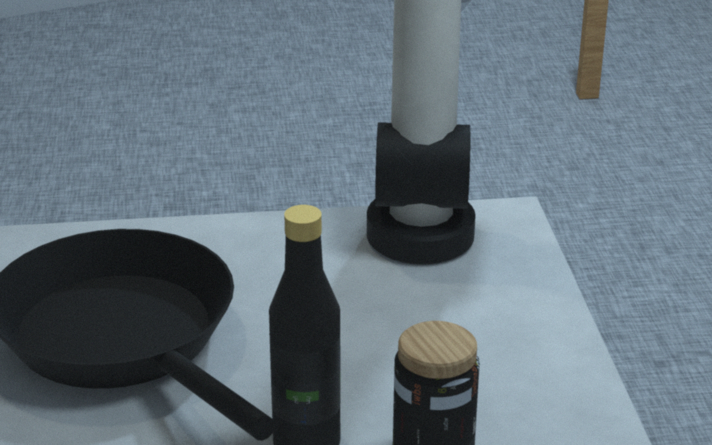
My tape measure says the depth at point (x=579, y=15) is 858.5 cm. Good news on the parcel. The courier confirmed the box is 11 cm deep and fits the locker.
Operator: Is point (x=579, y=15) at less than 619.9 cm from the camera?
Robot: no
